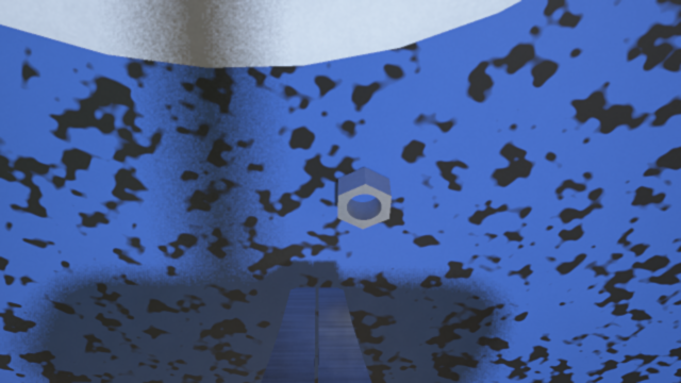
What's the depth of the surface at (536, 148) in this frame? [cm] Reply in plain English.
The camera is 13.6 centimeters from the surface at (536, 148).
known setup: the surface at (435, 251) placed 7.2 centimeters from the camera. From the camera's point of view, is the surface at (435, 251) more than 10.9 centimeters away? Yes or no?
no
